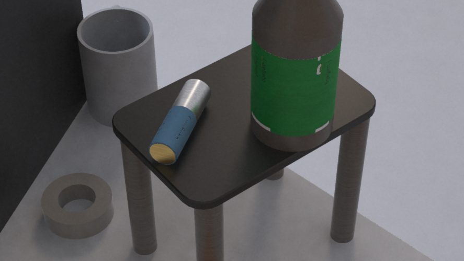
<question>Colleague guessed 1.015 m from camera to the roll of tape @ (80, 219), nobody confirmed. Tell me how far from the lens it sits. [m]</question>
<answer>About 0.798 m</answer>
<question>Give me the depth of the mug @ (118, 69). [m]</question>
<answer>About 0.851 m</answer>
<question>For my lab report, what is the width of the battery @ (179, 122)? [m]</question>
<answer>About 0.02 m</answer>
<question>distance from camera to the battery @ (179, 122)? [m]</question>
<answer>About 0.663 m</answer>
